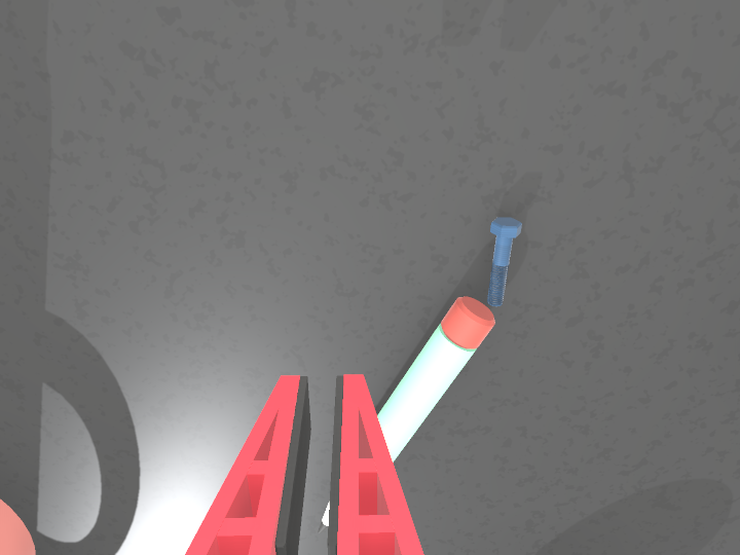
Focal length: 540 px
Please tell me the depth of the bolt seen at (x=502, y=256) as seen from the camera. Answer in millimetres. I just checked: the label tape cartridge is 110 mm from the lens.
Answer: 128 mm
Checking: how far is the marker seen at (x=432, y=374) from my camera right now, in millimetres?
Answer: 137 mm
